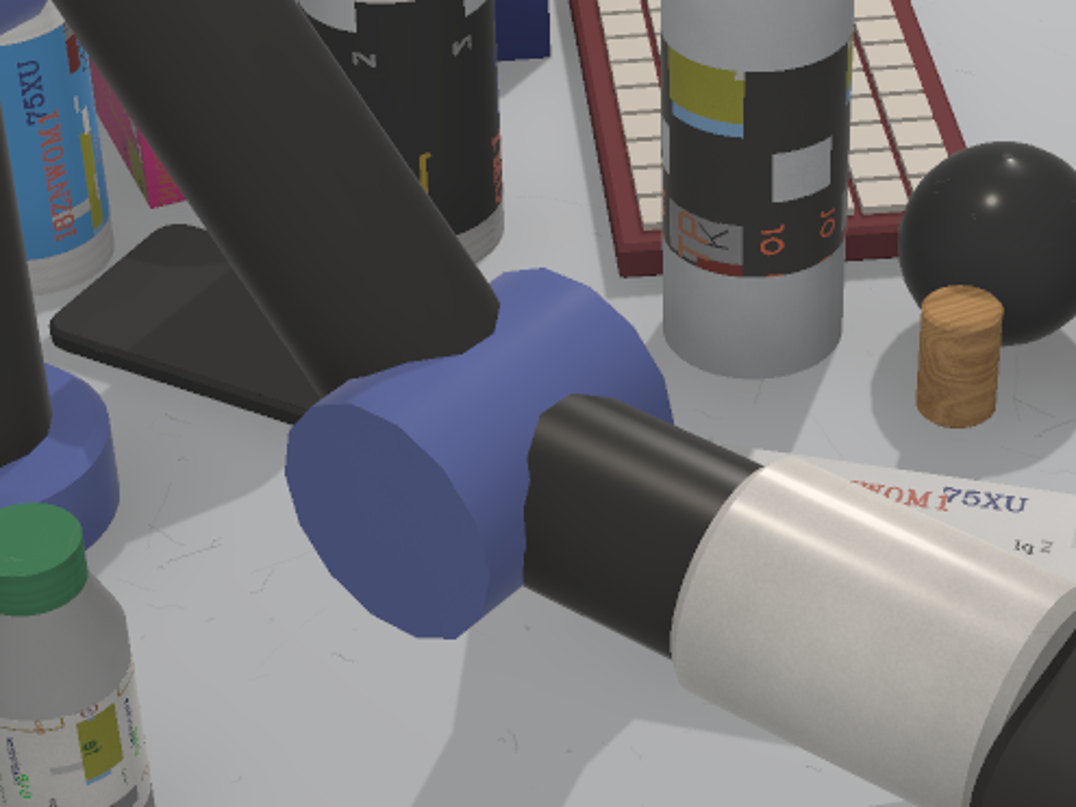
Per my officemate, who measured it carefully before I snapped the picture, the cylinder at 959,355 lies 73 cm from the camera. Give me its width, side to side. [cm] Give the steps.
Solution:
Distance from the camera = 73.0 cm (given)
Edge pixels: (920, 353), (998, 359)
Size in pixels = √((998 - 920)² + (359 - 353)²) = 78 px
Focal length ≈ 2880 px
Real size = distance from the camera · size in pixels / focal length = 73.0 · 78 / 2880 = 2.0 cm
